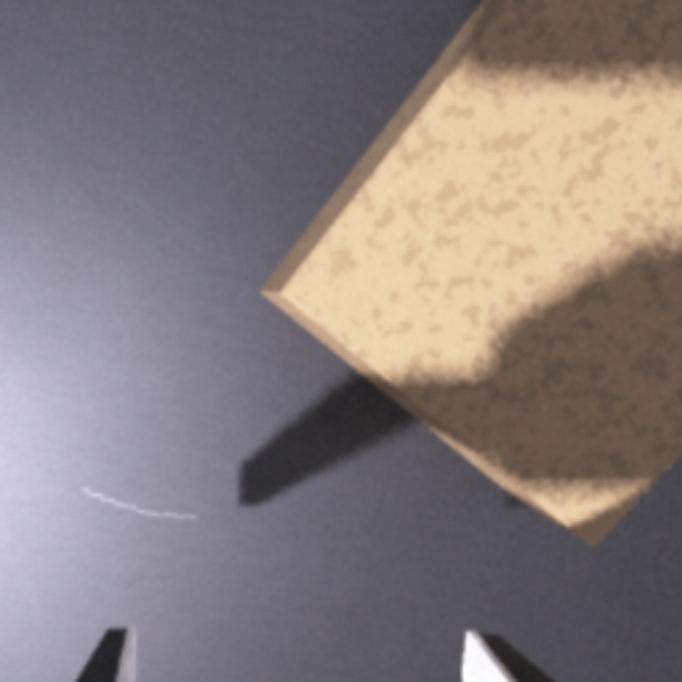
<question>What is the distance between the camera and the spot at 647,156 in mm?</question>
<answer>159 millimeters.</answer>
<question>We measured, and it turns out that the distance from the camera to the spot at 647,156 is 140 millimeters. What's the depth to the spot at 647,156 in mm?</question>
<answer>It's 140 millimeters, as stated.</answer>
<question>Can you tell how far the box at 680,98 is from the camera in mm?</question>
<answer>Depth: 140 millimeters.</answer>
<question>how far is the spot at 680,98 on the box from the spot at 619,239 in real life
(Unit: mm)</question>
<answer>24 millimeters</answer>
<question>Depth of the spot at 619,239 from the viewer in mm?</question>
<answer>140 millimeters.</answer>
